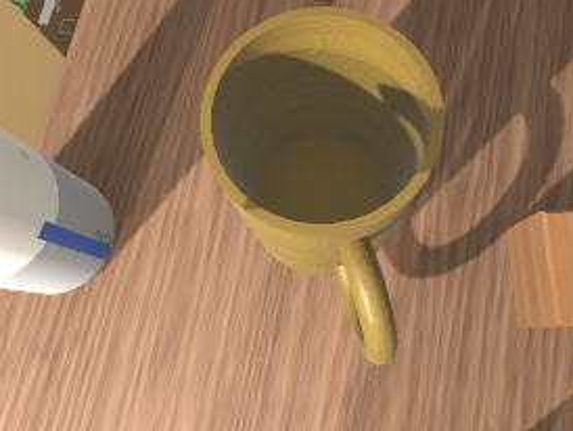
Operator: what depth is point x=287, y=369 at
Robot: ~9.2 in
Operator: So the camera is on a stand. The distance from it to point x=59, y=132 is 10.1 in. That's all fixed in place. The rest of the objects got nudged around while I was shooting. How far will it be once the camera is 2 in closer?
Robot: 8.1 in
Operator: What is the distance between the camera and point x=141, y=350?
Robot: ~9.2 in
